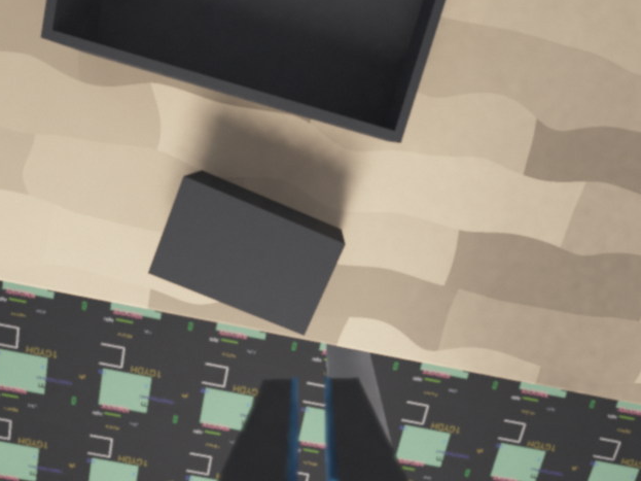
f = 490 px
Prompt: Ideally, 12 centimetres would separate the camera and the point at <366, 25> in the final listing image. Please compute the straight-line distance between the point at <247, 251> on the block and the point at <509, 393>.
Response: 118.8 centimetres

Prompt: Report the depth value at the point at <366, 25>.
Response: 28.6 centimetres

